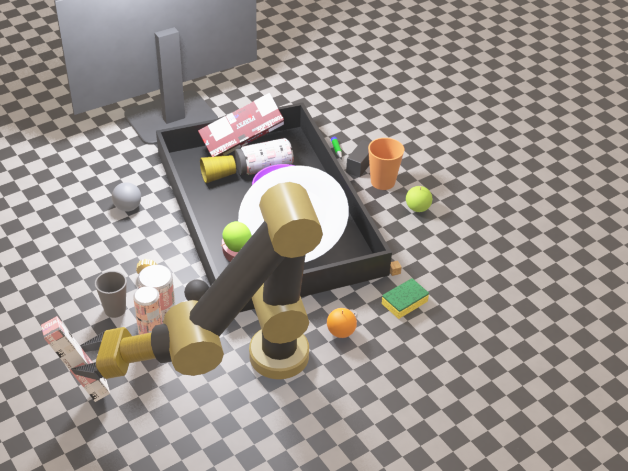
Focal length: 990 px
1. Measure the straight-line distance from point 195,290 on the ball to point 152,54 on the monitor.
0.7 meters
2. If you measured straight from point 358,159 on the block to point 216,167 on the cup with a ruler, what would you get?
0.36 meters
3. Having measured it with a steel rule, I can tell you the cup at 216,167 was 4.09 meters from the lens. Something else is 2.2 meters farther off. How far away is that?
6.29 meters
